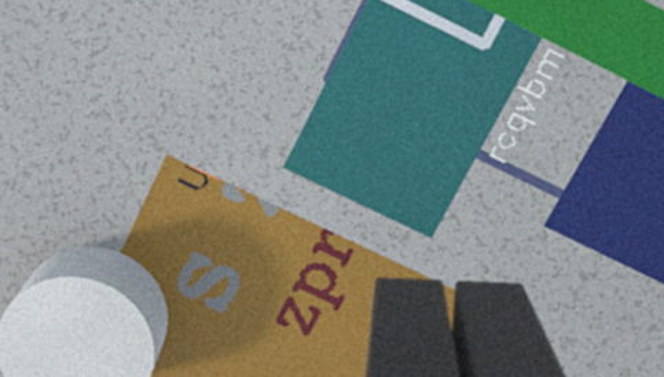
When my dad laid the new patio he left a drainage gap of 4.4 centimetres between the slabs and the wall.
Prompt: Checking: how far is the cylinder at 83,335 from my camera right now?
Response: About 27 centimetres.

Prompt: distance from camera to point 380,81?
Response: About 27 centimetres.

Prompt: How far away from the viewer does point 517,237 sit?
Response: About 28.2 centimetres.

